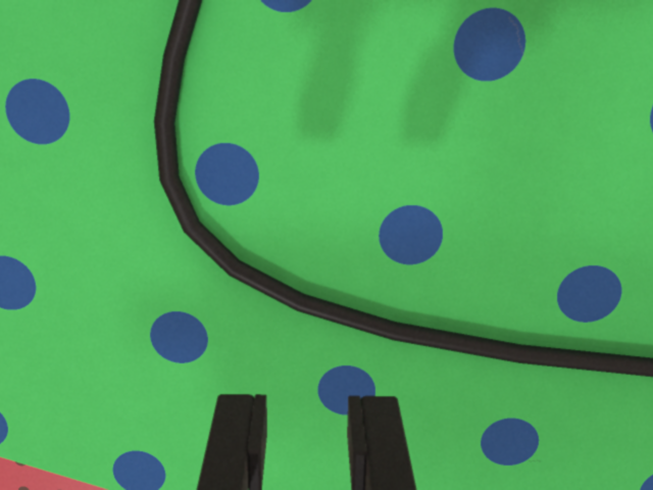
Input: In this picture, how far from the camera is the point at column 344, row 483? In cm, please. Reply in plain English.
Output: 21.6 centimetres.
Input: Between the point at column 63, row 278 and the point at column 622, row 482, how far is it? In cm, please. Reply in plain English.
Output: Around 18 centimetres.
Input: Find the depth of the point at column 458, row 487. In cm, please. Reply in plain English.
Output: 21.5 centimetres or so.
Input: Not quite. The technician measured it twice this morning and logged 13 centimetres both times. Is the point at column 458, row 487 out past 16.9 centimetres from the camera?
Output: No.
